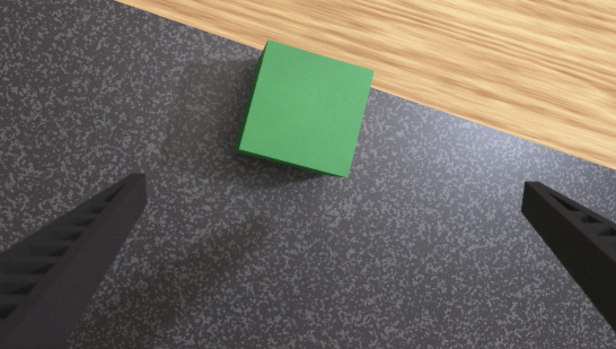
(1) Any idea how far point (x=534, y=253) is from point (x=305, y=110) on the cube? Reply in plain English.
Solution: A string stretched from point (x=305, y=110) on the cube to point (x=534, y=253) would measure 14 centimeters.
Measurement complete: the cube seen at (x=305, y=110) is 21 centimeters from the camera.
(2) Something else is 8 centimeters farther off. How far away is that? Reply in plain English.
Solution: That would be 29 centimeters.
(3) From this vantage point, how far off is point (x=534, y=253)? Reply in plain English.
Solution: The range from the camera to point (x=534, y=253) is 27 centimeters.
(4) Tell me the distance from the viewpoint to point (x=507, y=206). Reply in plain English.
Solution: The depth of point (x=507, y=206) is 27 centimeters.
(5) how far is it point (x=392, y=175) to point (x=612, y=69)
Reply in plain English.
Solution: Going straight from point (x=392, y=175) to point (x=612, y=69) covers 12 centimeters.
